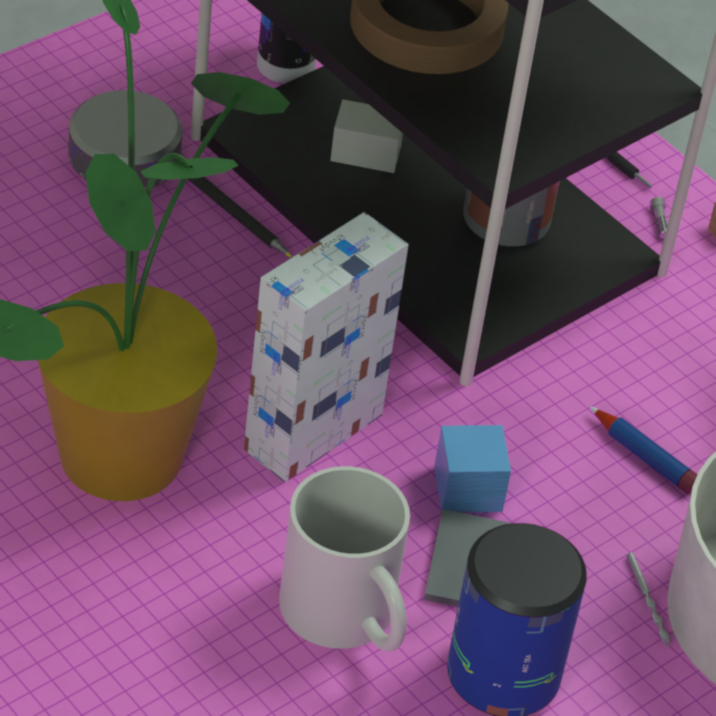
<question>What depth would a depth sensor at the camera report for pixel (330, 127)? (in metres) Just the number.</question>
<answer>2.01</answer>
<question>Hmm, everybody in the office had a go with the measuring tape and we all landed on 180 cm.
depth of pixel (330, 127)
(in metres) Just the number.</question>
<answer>1.8</answer>
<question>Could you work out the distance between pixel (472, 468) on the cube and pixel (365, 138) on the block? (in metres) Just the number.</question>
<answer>0.3</answer>
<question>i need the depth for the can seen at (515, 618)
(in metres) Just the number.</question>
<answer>1.41</answer>
